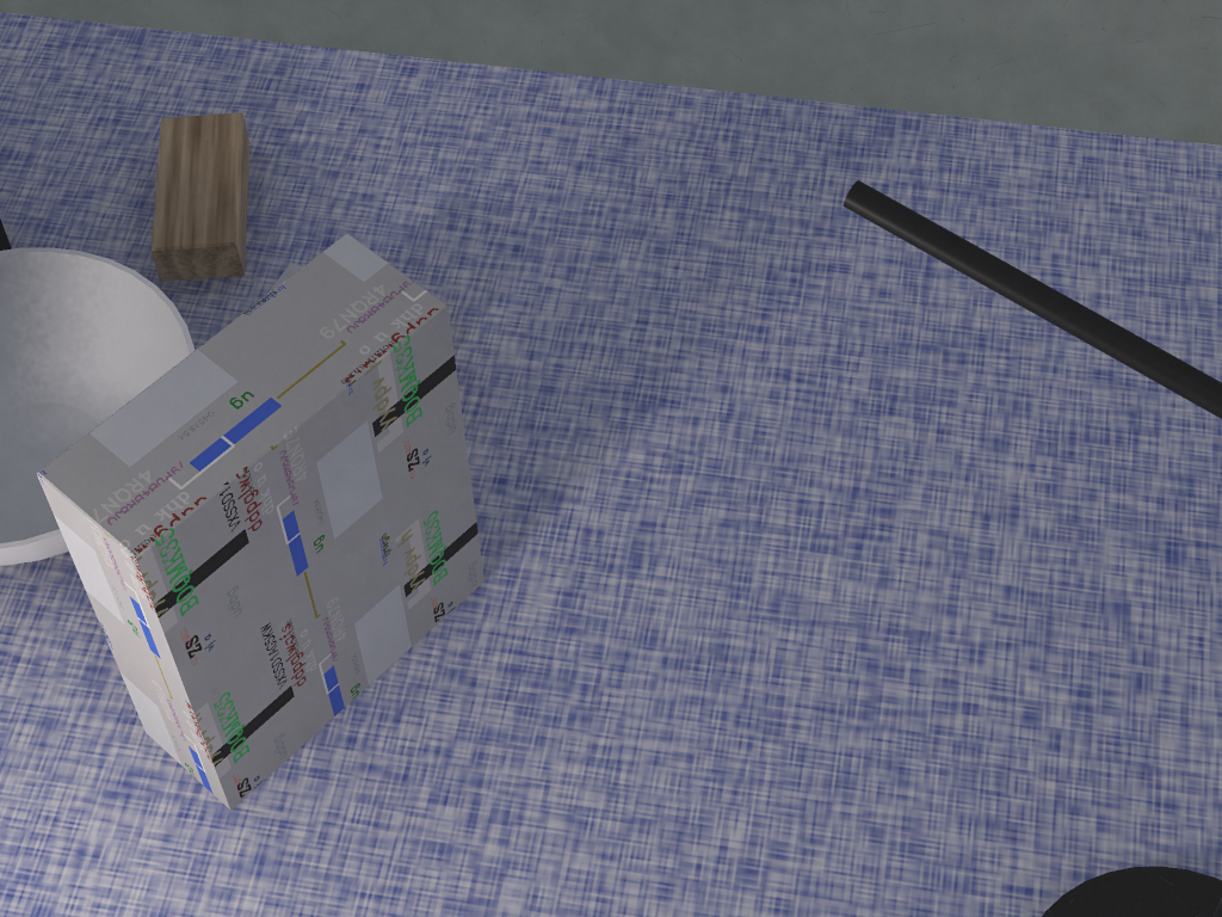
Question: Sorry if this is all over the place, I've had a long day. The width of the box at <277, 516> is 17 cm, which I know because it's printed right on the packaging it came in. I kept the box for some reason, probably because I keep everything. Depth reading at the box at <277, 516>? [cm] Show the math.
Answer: True span ≈ 17.0 cm, as given
Edge pixels: (114, 656), (459, 389)
Span in pixels = sqrt((459 - 114)^2 + (656 - 389)^2) = 436 px
Focal length ≈ 2100 px
Depth = focal length * true span / span in pixels = 2100 * 17.0 / 436 = 81.9 cm
